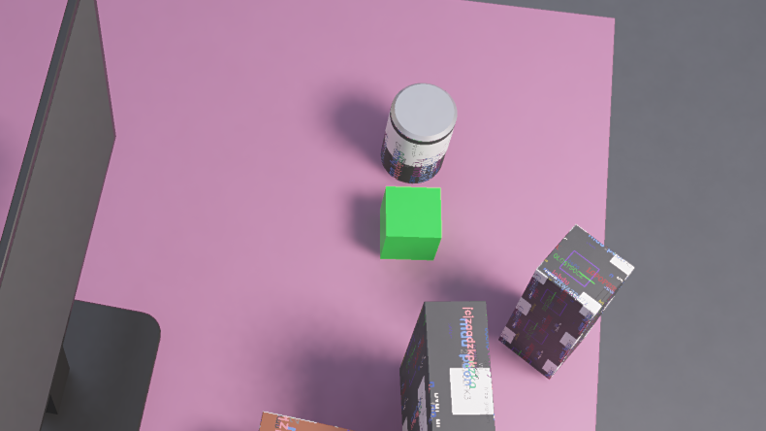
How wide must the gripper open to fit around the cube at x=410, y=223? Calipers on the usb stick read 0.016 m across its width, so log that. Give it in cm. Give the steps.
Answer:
Distance ≈ 152.2 cm
Edges: (380, 223), (440, 223)
Size in pixels = 440 - 380 = 60 px
Focal length ≈ 1370 px
True size = distance · size in pixels / focal length = 152.2 · 60 / 1370 = 6.7 cm
